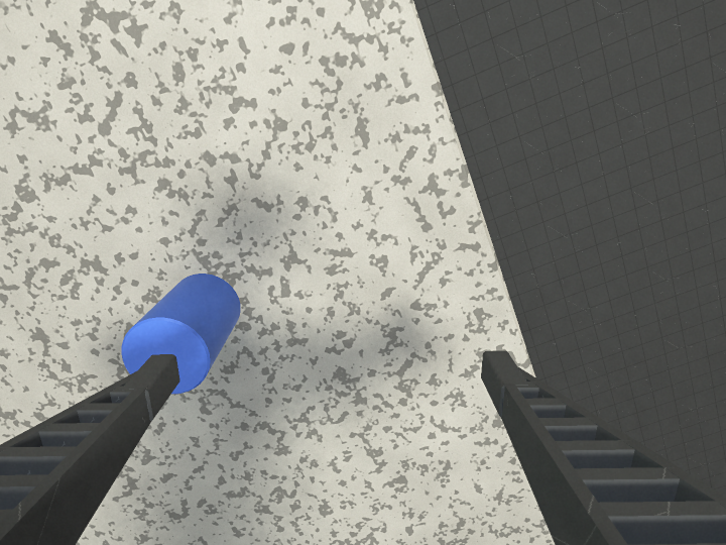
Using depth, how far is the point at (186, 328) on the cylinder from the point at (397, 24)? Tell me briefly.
16.8 cm

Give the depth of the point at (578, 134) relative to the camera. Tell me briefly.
93.3 cm or so.

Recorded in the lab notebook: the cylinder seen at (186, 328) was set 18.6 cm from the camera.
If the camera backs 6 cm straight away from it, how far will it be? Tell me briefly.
Going by the figure you gave, it's 24.6 cm.

